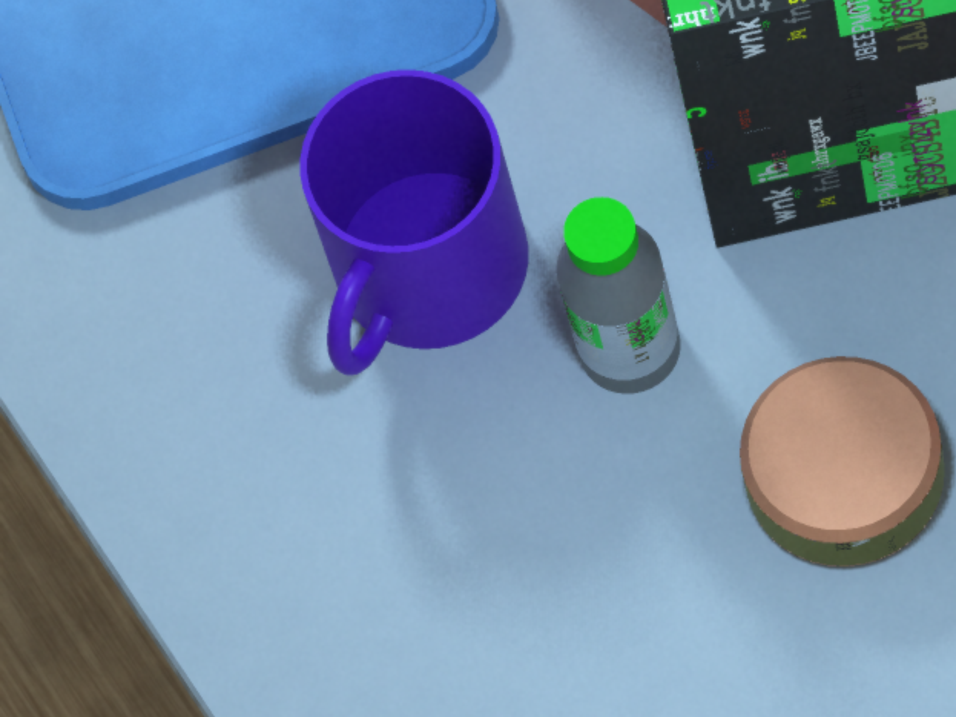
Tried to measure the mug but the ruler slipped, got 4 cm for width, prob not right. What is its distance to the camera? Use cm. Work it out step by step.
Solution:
Actual size ≈ 8.7 cm
Edges: (318, 231), (515, 200)
Apparent size = √((515 - 318)² + (231 - 200)²) = 199 px
Focal length ≈ 6310 px
Distance from the camera = focal length × actual size / apparent size = 6310 × 8.7 / 199 = 275.9 cm
